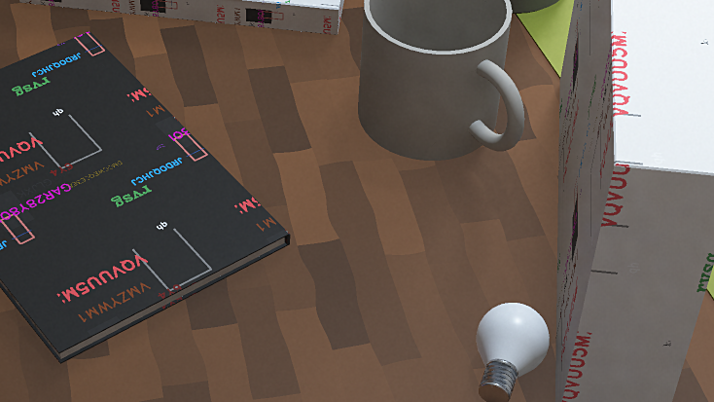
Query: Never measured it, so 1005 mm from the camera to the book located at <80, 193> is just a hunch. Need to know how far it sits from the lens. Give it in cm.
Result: 90.4 cm
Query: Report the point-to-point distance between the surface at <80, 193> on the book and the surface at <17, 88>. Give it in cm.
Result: 10.2 cm
